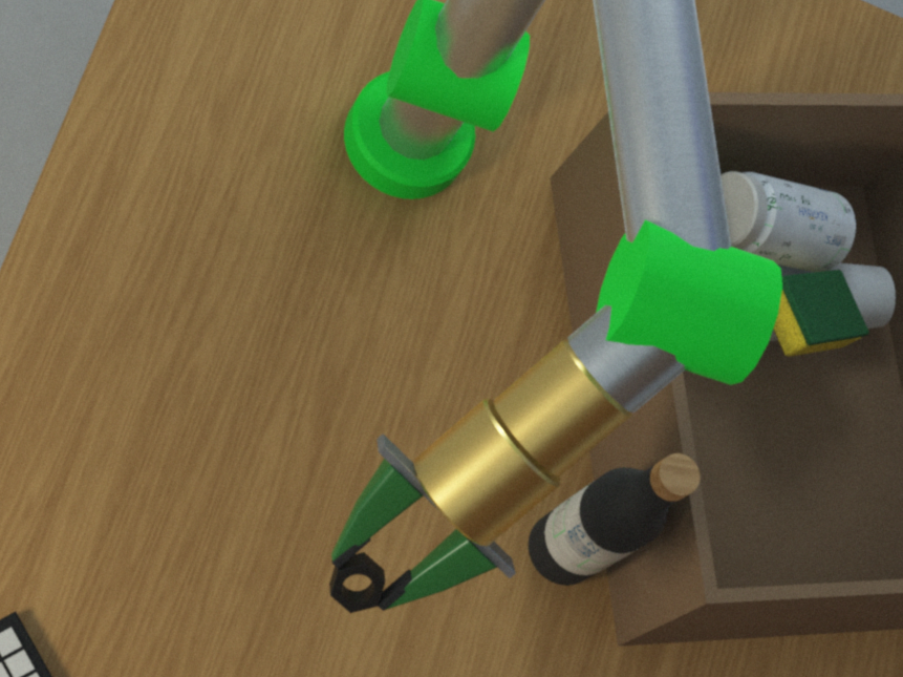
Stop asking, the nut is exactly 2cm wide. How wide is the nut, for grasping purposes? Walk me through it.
Physical span = 2.0 cm (given)
Answer: 2.0 cm
